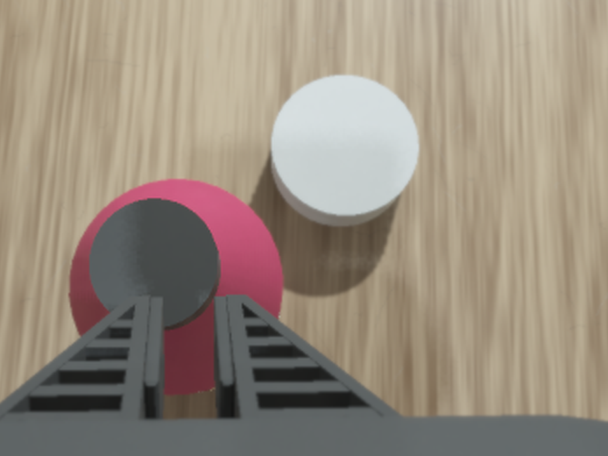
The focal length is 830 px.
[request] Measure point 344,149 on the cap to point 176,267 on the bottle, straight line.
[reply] Measured in 3D, the distance from point 344,149 on the cap to point 176,267 on the bottle is 15.1 cm.
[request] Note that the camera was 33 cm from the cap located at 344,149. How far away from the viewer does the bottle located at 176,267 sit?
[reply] The bottle located at 176,267 is at a depth of 19 cm.
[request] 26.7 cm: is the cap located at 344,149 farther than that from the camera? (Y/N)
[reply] Y
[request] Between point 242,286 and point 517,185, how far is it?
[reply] Point 517,185 and point 242,286 are 17.5 cm apart.
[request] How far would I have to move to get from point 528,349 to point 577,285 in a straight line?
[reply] A string stretched from point 528,349 to point 577,285 would measure 3.3 cm.
